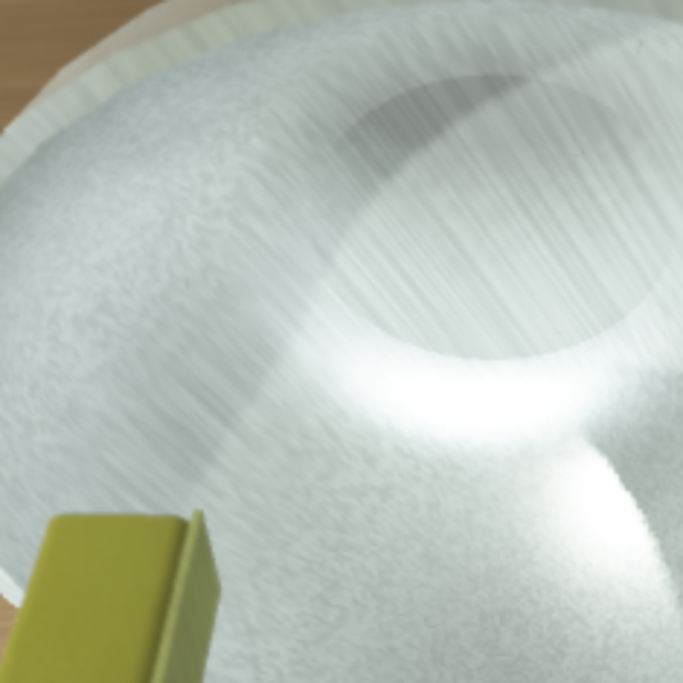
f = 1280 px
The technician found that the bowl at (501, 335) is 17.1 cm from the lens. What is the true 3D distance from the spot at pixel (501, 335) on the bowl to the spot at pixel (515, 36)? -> 4.6 cm
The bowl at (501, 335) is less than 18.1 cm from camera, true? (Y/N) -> Y
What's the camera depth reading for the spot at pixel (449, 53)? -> 14.1 cm
